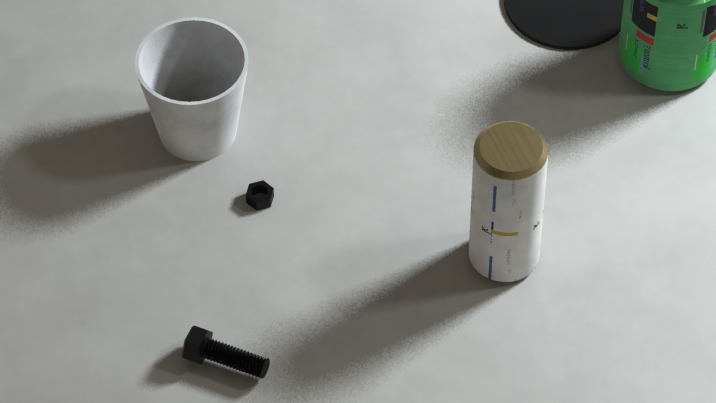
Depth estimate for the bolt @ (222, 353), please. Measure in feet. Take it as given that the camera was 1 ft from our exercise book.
6.1
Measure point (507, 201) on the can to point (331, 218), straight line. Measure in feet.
0.6
